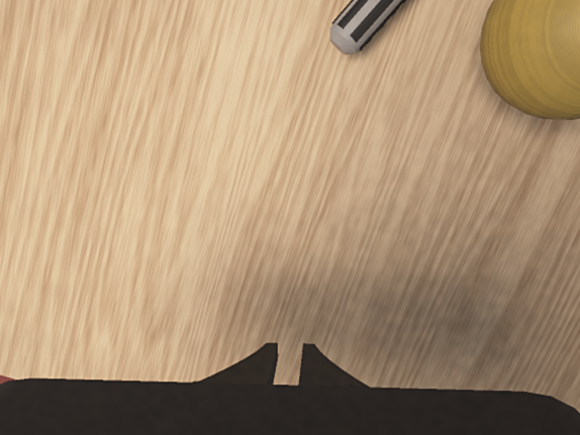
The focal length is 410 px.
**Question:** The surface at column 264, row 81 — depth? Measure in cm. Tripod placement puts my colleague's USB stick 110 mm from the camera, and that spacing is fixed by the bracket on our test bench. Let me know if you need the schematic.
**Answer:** approximately 17.3 centimetres

